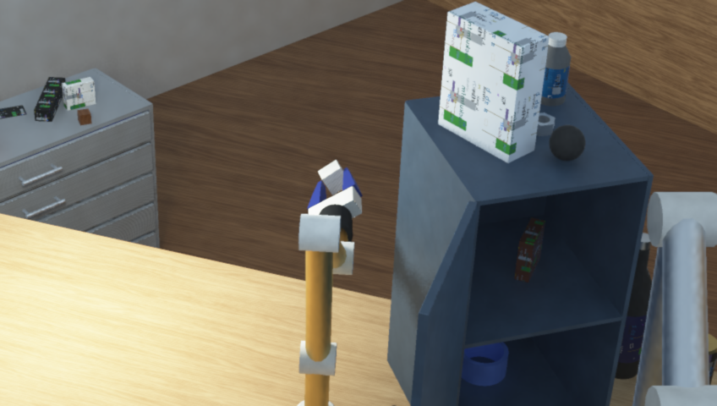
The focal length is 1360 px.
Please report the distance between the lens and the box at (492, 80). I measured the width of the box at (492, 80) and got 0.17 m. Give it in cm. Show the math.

Real size ≈ 17.0 cm (as stated)
Edges: (442, 75), (542, 89)
Size in pixels = √((542 - 442)² + (89 - 75)²) = 101 px
Depth = focal length × real size / size in pixels = 1360 × 17.0 / 101 = 228.9 cm
